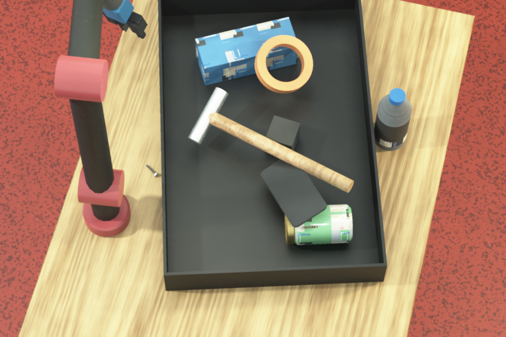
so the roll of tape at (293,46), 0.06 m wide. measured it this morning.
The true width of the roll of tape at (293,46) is 0.06 m.
